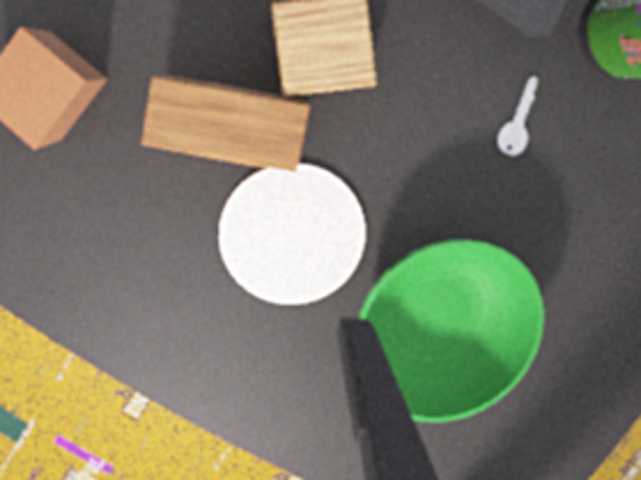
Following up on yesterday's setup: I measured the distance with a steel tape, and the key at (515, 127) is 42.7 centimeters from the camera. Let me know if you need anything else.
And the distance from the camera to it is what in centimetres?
42.7 centimeters
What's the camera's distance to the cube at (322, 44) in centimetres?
approx. 35 centimeters
